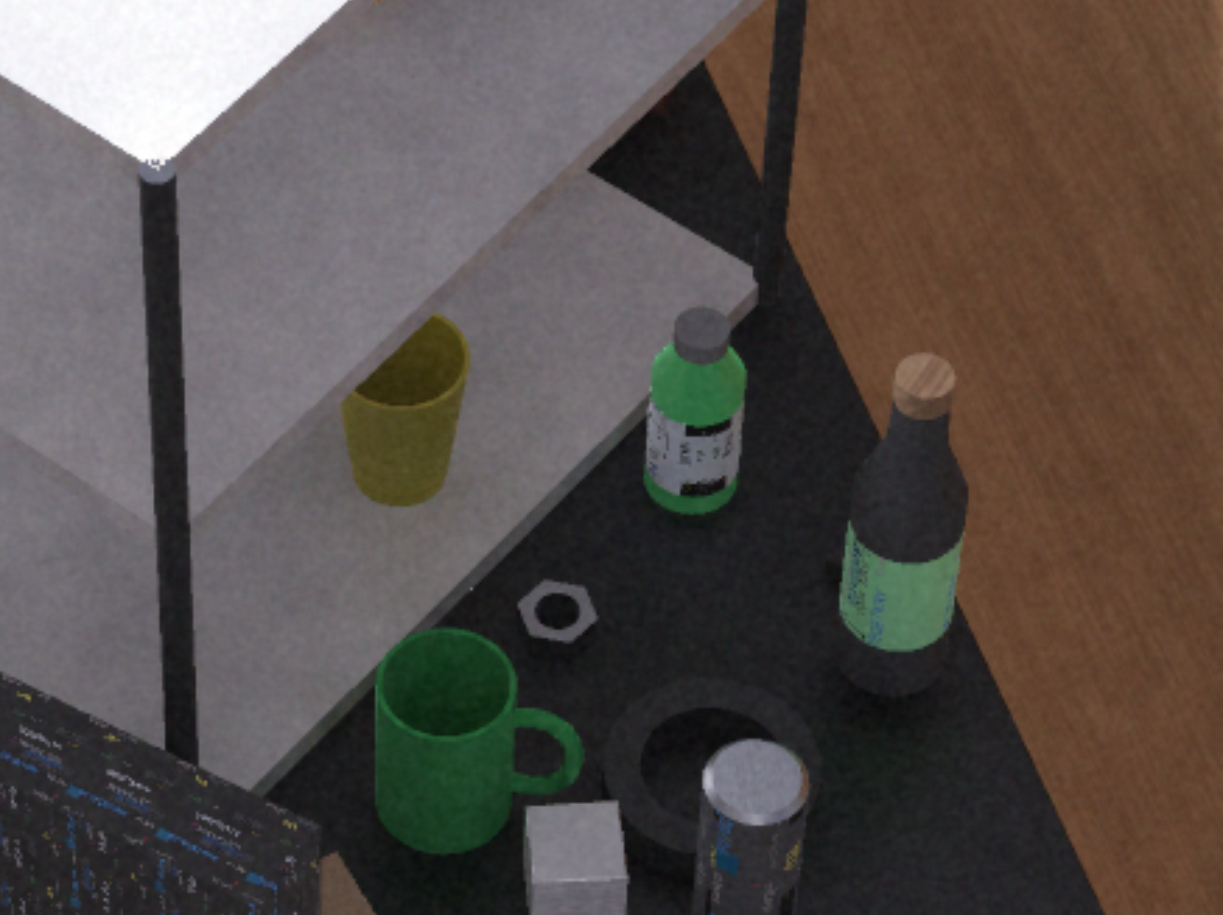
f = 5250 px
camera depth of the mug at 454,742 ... 267 cm
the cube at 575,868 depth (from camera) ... 268 cm
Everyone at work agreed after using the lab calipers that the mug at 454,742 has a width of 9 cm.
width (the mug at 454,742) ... 9 cm
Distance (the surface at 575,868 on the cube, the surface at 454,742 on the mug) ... 9 cm
